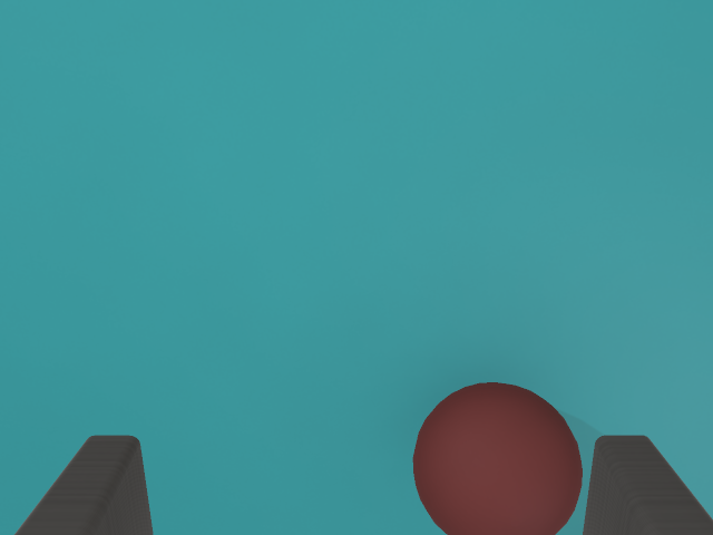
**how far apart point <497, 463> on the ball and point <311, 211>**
around 7.1 cm

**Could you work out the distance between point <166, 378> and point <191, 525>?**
around 4.7 cm

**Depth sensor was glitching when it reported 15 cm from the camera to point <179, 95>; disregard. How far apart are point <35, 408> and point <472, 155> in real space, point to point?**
around 13 cm

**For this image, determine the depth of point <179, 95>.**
around 15.5 cm

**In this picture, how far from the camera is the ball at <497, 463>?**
around 14.9 cm

